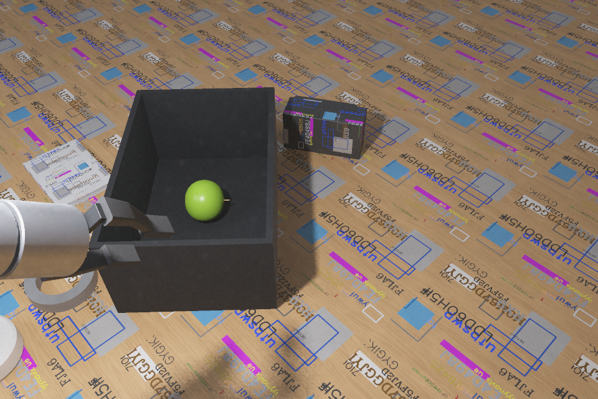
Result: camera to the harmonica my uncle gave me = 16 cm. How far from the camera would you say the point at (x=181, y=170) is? 110.7 cm
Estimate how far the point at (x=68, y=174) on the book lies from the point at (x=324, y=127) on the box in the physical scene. 52.6 cm
